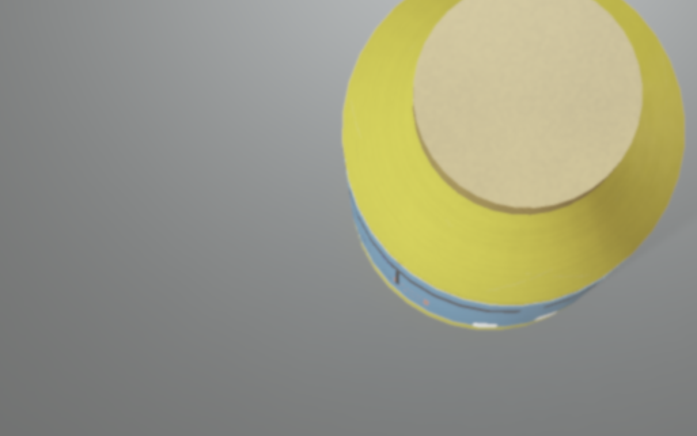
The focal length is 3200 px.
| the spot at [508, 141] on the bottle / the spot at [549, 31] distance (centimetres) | 1.5 |
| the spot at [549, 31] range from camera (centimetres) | 42 |
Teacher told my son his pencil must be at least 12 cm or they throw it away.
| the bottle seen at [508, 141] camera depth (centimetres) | 41.9 |
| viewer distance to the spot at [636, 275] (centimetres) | 57.2 |
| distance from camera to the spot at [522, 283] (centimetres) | 45.9 |
